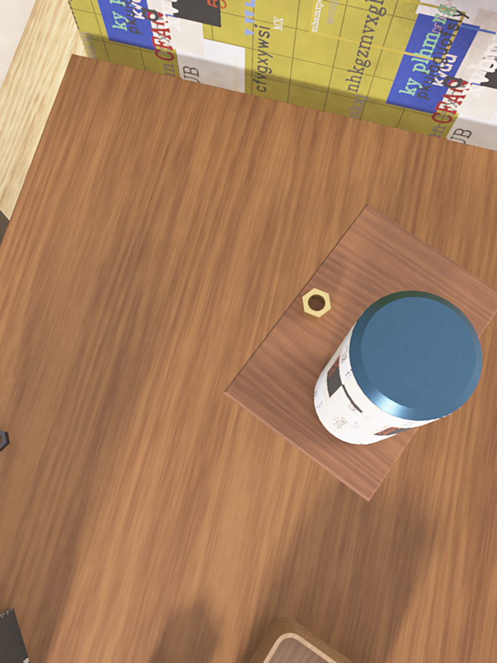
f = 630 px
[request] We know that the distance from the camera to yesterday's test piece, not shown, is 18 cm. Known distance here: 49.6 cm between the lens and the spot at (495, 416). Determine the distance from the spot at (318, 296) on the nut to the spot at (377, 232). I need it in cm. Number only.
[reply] 4.7
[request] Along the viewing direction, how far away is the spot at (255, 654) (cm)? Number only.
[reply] 44.6
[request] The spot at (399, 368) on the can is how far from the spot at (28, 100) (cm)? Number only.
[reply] 121.4
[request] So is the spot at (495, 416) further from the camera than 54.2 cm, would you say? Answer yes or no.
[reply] No.
